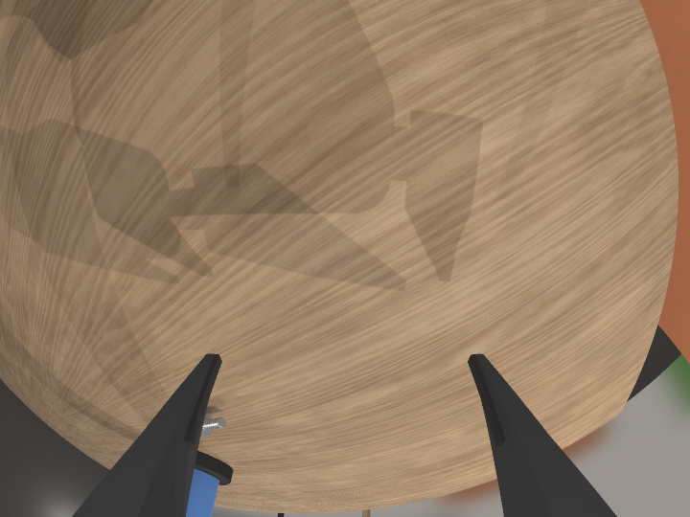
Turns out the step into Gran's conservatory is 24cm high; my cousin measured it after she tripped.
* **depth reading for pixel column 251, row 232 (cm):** 9.9
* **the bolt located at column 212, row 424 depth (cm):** 16.1
